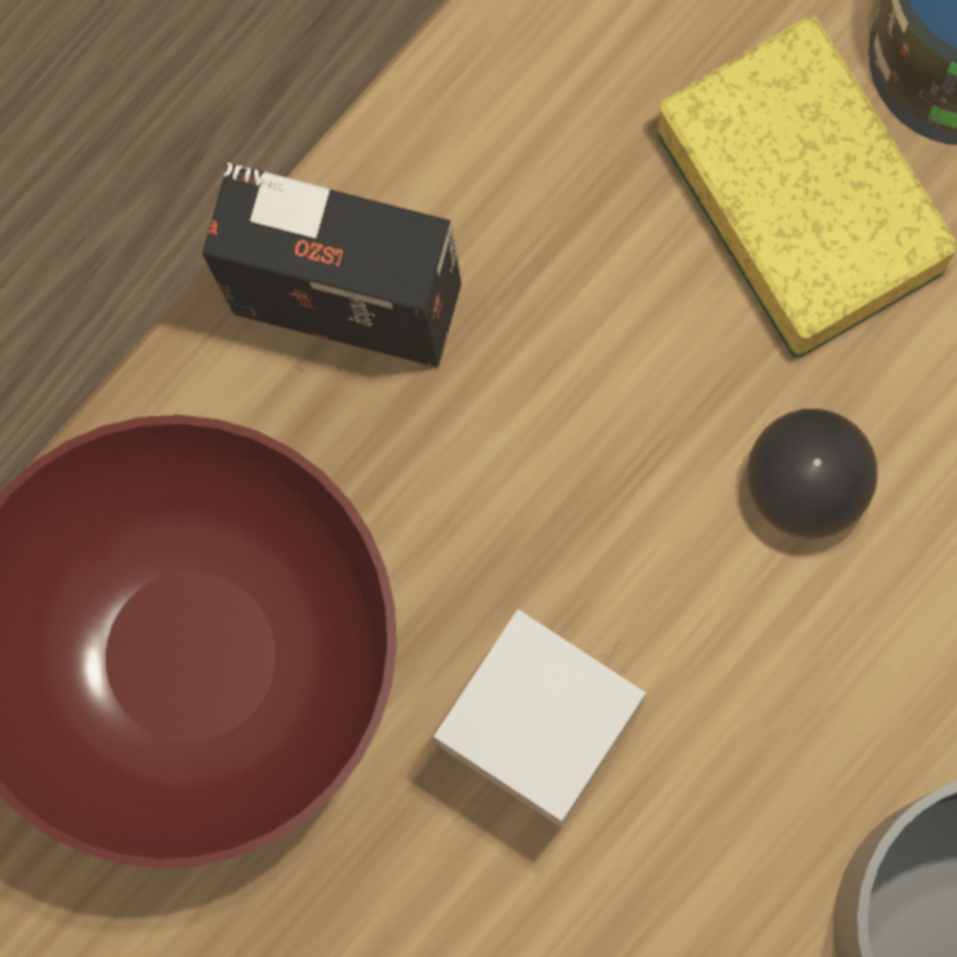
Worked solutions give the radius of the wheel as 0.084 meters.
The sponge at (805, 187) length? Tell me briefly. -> Looks like 0.096 meters.
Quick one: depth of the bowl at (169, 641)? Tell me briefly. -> Its depth is about 0.974 meters.
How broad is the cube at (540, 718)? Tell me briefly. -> That'd be about 0.049 meters.
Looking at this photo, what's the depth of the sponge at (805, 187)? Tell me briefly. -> I'd say 0.956 meters.
